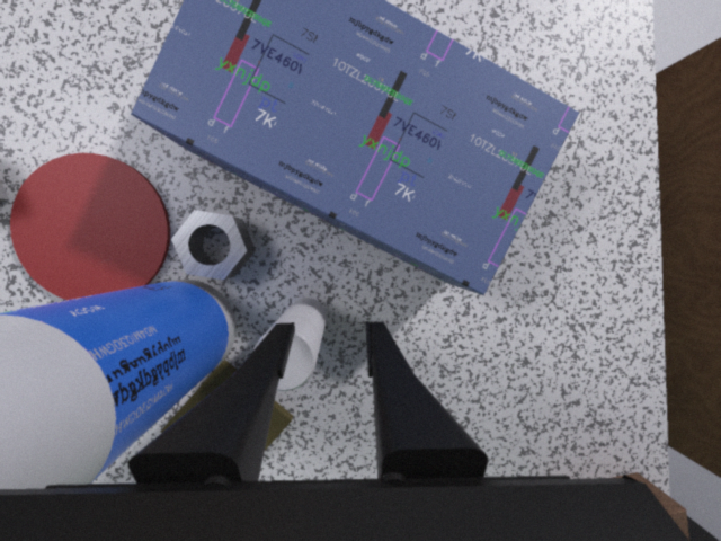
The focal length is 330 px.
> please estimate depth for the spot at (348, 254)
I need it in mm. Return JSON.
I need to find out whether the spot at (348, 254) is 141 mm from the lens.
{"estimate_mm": 219}
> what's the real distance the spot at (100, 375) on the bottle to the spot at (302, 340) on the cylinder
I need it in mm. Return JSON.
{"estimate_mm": 65}
